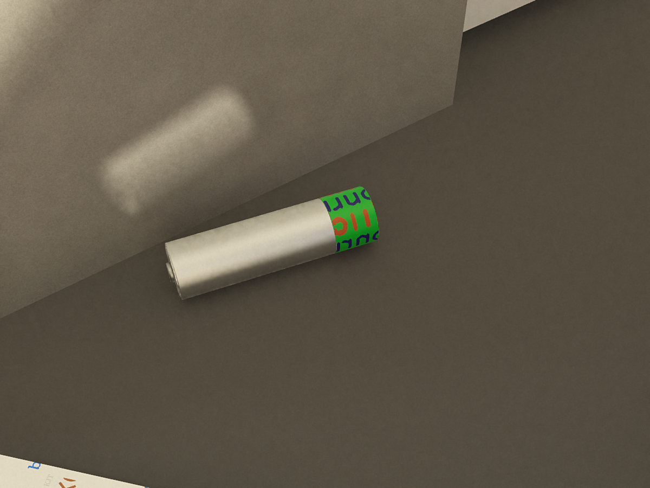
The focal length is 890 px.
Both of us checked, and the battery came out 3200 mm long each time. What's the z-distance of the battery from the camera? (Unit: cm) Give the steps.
3200 mm can't be right, so I'll go by the picture.
True size ≈ 6.6 cm
Opposite edges: (168, 273), (375, 211)
Size in the image = √((375 - 168)² + (273 - 211)²) = 216 px
Depth = focal length × true size / size in the image = 890 × 6.6 / 216 = 27.2 cm
